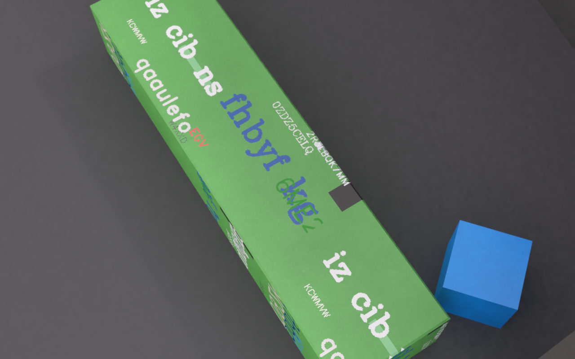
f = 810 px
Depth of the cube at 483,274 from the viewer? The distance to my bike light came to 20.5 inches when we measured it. 12.2 inches
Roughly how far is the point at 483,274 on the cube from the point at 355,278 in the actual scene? 2 inches
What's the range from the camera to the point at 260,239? 12.1 inches
